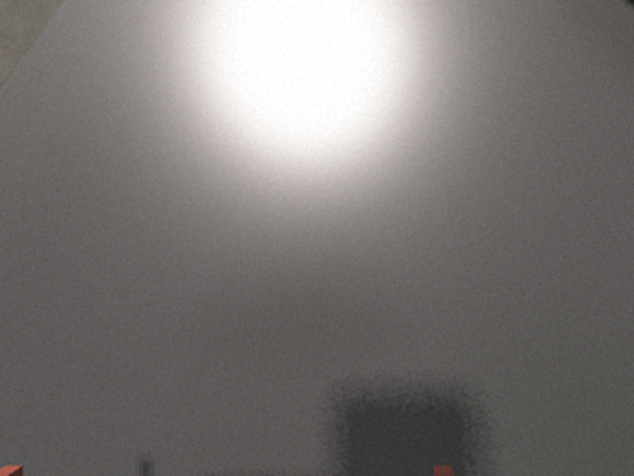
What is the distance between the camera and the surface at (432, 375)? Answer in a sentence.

Measured from the camera, the surface at (432, 375) is 6.3 inches away.

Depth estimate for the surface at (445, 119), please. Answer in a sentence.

Measured from the camera, the surface at (445, 119) is 6.2 inches away.

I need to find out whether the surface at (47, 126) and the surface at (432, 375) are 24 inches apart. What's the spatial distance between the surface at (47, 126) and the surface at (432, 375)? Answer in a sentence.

The 3D distance between the surface at (47, 126) and the surface at (432, 375) comes to 5.6 inches.

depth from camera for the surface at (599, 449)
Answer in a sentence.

The range from the camera to the surface at (599, 449) is 6.2 inches.

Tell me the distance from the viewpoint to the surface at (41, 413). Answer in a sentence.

Along the camera's viewing axis, the surface at (41, 413) is 6.6 inches out.

